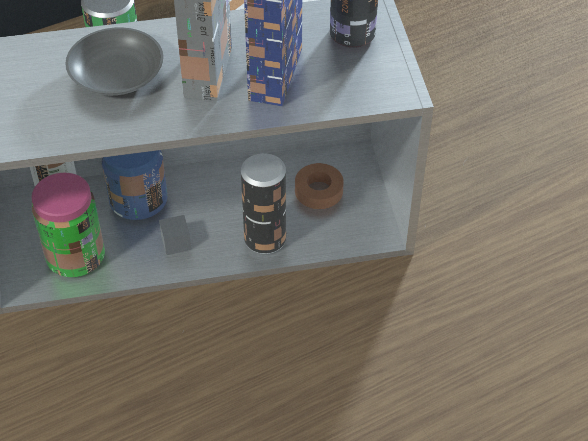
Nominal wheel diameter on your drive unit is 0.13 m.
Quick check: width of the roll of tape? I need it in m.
0.06 m
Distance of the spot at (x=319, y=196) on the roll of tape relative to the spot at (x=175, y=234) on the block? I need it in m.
0.19 m
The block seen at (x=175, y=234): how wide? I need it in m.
0.03 m
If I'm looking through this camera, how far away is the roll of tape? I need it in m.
1.44 m
